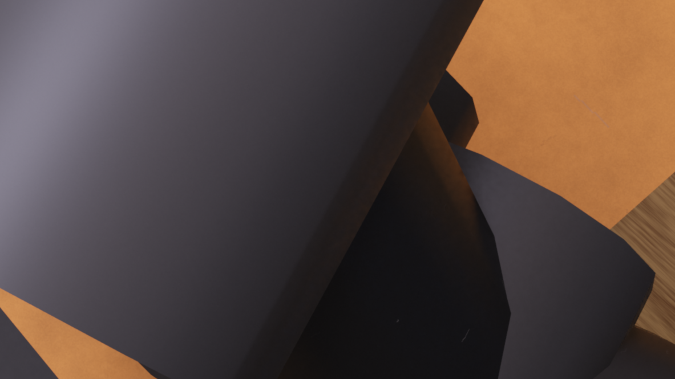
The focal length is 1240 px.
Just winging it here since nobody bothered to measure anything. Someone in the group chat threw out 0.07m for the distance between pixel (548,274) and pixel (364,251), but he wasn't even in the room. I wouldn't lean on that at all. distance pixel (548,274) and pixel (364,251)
0.09m.
